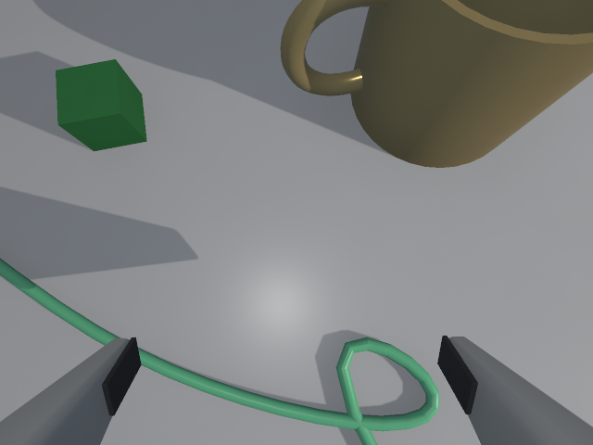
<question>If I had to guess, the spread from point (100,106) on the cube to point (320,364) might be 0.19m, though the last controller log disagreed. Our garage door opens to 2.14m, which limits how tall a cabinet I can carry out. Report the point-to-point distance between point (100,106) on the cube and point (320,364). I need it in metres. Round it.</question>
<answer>0.15</answer>
